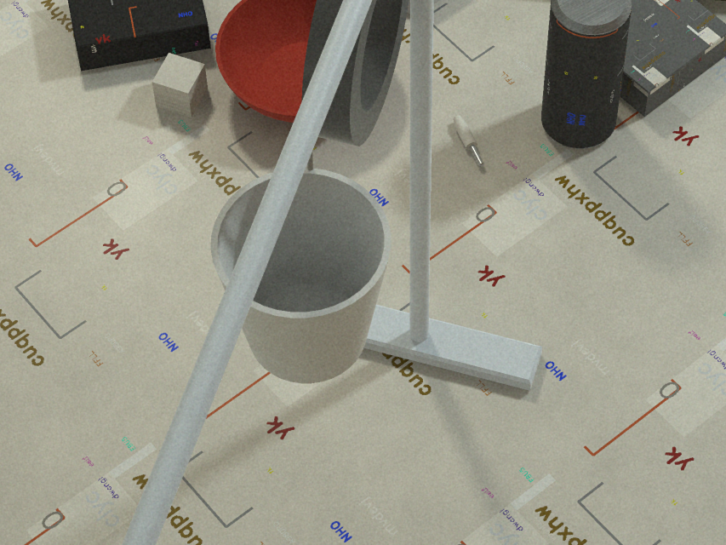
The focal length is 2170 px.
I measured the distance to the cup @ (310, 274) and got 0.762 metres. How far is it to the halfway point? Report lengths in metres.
That comes to 0.381 metres.
